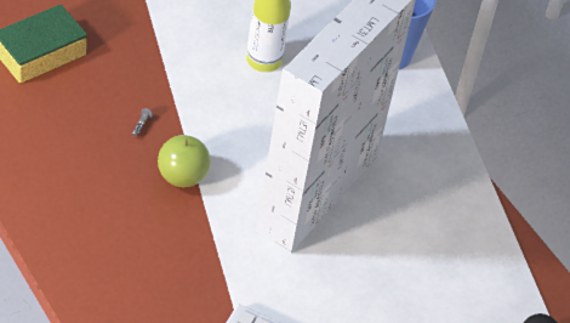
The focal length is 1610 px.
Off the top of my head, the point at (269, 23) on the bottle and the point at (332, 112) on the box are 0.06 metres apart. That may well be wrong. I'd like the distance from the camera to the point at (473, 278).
It's roughly 1.91 metres from the lens.
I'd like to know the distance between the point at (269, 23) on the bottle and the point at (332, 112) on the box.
I'd say 0.3 metres.
